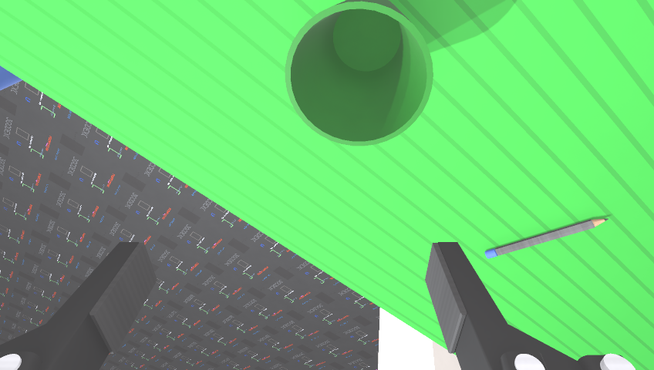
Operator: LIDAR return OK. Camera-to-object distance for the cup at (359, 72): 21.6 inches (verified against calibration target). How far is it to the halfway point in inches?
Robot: 10.8
